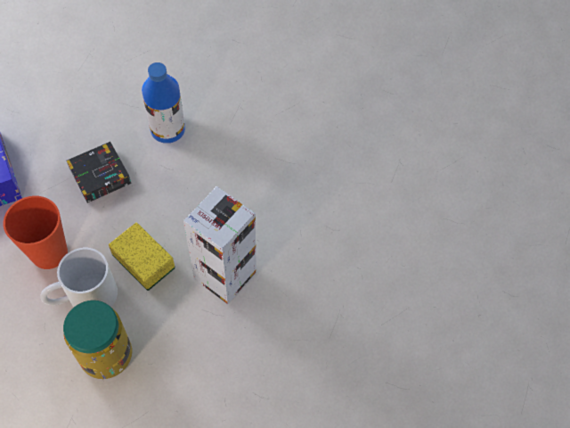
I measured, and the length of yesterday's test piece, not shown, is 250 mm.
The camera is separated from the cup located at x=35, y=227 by 1287 mm.
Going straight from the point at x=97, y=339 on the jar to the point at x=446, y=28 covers 914 mm.
